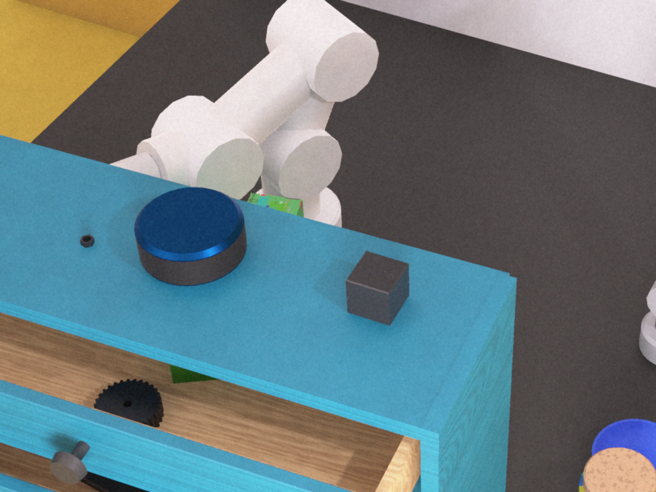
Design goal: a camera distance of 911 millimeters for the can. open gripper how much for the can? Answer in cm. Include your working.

Depth ≈ 114.2 cm
Edge pixels: (137, 245), (245, 227)
Size in pixels = √((245 − 137)² + (245 − 227)²) = 109 px
Focal length ≈ 1470 px
Real size = depth × size in pixels ÷ focal length = 114.2 × 109 ÷ 1470 = 8.5 cm
